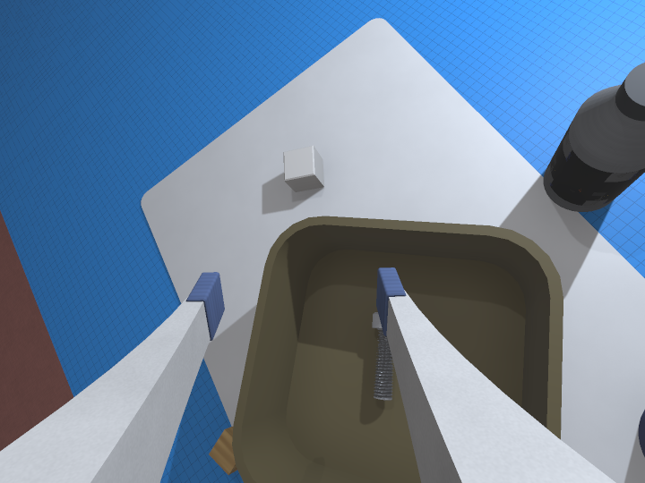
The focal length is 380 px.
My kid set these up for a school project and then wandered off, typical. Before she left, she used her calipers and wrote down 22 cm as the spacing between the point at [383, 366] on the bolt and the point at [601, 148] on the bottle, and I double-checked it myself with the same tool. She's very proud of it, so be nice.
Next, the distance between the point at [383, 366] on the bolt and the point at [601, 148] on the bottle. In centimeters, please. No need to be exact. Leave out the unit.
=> 22
